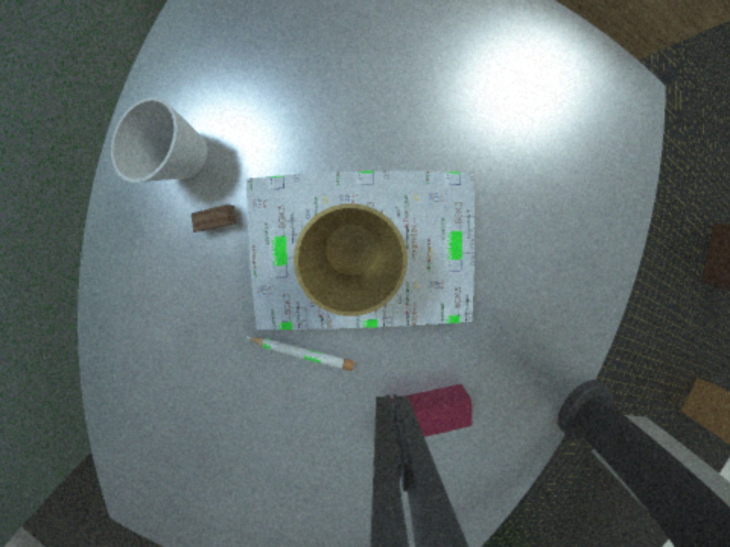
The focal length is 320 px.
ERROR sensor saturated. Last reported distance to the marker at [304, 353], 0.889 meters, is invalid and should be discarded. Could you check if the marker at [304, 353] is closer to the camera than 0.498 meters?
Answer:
Yes
